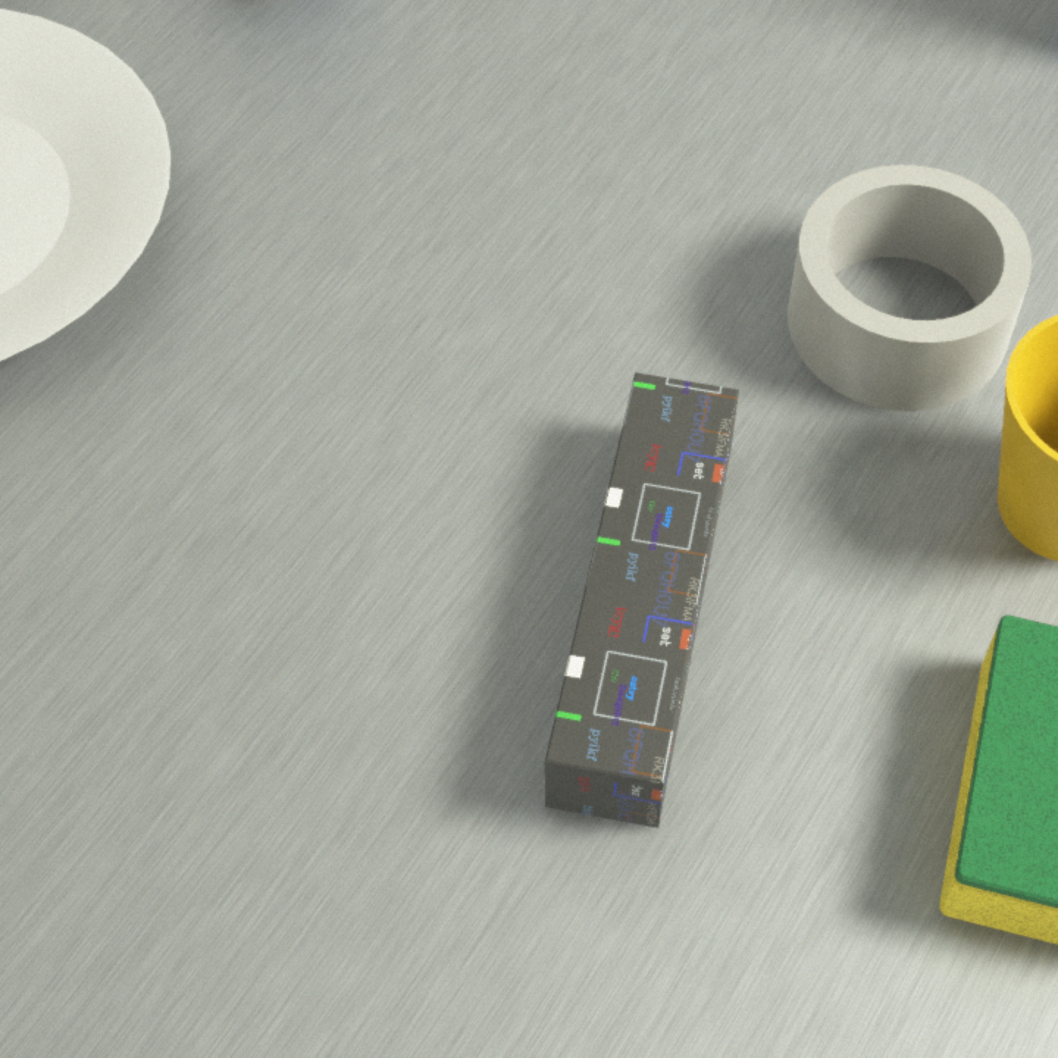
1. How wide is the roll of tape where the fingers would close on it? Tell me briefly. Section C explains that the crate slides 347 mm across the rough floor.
Something like 95 mm.
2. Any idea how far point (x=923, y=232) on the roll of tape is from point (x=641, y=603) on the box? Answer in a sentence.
It's about 245 mm.
